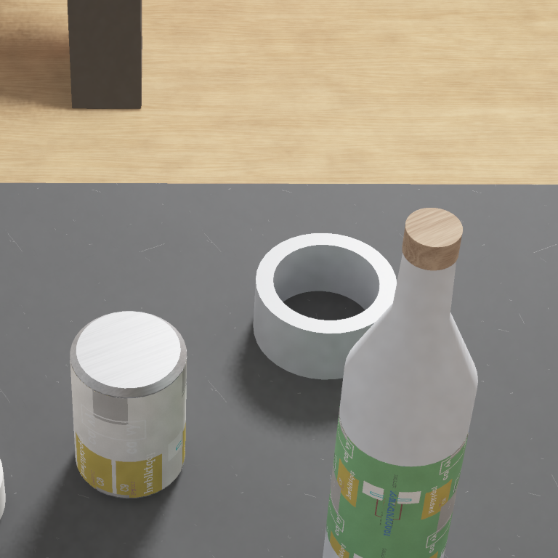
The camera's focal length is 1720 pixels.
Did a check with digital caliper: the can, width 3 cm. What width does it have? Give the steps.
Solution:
Real size = 3.0 cm (as stated)
Answer: 3.0 cm
